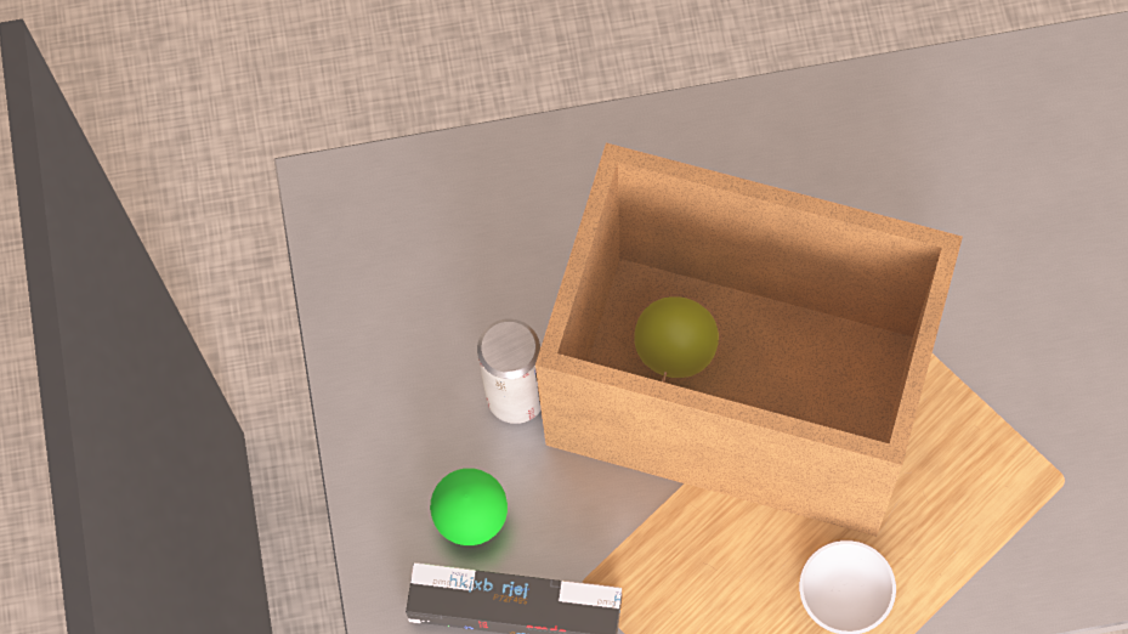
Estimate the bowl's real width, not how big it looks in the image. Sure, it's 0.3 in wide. Roughly 0.3 ft. The 0.3 in figure must have the wrong number or unit.
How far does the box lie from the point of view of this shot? 6.7 ft
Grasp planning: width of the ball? 0.2 ft
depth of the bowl 6.8 ft
